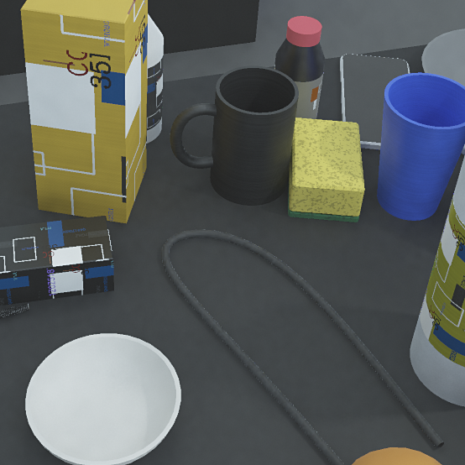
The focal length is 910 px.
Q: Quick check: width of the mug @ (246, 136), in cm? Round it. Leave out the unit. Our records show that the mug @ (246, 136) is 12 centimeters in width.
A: 12
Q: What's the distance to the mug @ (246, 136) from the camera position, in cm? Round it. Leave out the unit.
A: 88
